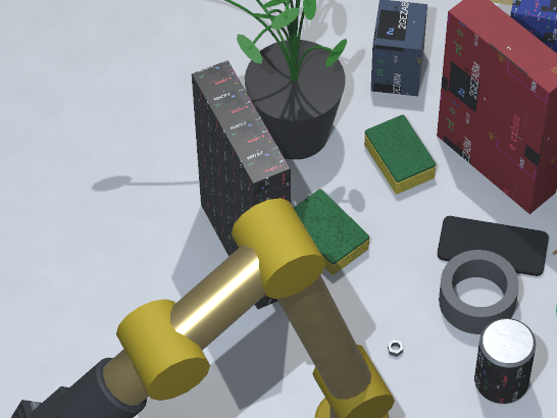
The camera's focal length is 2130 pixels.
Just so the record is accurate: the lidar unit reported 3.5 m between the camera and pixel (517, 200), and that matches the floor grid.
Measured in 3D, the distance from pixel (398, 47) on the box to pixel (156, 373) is 1.05 m.
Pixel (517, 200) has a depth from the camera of 3.5 m.
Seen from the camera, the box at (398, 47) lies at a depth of 3.52 m.
